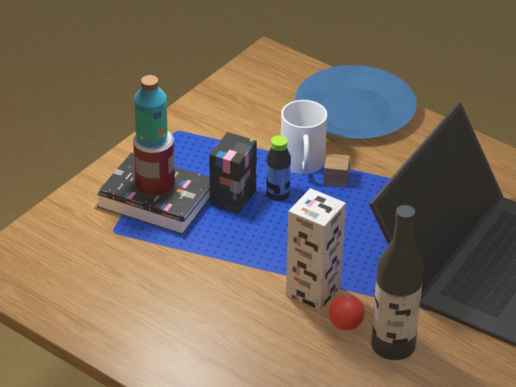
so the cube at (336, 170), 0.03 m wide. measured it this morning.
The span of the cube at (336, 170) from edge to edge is 0.03 m.
